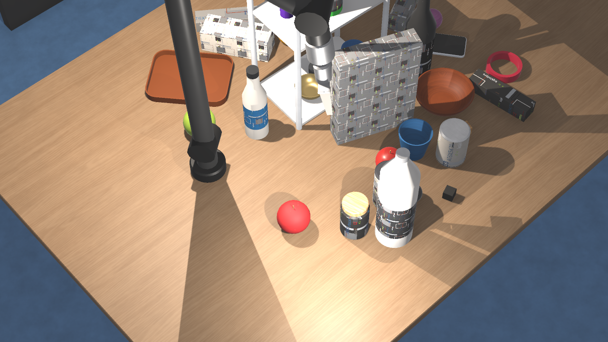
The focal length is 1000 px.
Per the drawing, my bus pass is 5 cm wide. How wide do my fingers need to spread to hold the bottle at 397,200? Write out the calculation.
Depth ≈ 219.8 cm
Opposite edges: (378, 195), (417, 199)
Size in the image = √((417 − 378)² + (199 − 195)²) = 39 px
Physical size = depth × size in the image ÷ focal length = 219.8 × 39 ÷ 1000 = 8.6 cm
